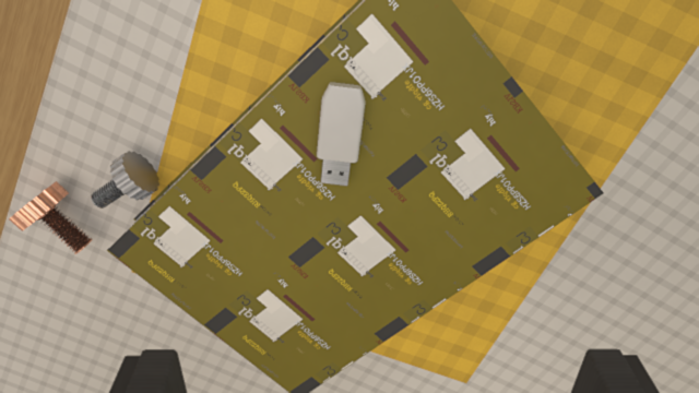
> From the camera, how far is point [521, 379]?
0.331m
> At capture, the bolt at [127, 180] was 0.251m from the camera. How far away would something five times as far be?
1.255m
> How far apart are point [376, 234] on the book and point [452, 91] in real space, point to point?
0.076m
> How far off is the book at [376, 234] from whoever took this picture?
0.249m
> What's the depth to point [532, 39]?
0.24m
